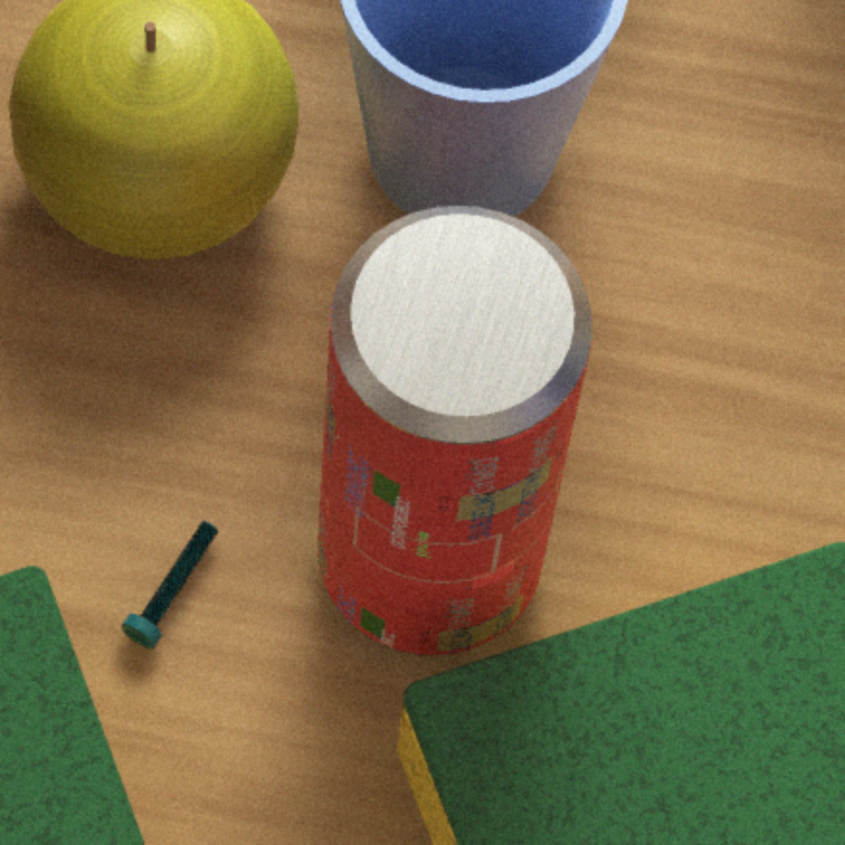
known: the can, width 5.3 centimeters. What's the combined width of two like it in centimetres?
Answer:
10.6 centimeters.
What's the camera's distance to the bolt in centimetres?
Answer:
83.3 centimeters.
